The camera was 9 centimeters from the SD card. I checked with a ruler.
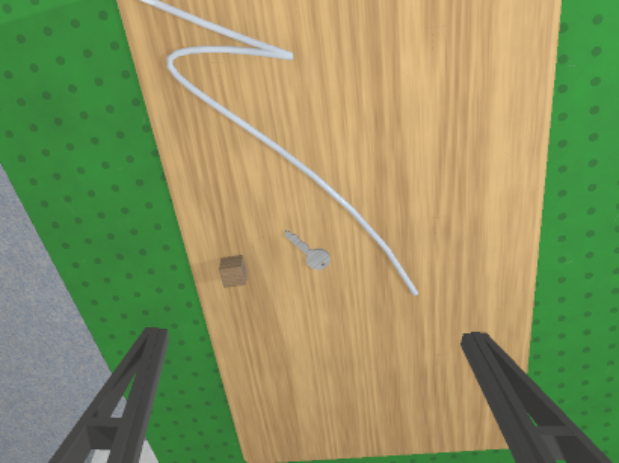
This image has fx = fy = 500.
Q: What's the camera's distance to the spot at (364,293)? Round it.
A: 51 centimeters
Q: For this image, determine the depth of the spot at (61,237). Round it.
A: 46 centimeters
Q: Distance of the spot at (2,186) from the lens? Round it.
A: 145 centimeters
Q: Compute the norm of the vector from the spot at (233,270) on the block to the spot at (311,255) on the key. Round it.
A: 8 centimeters
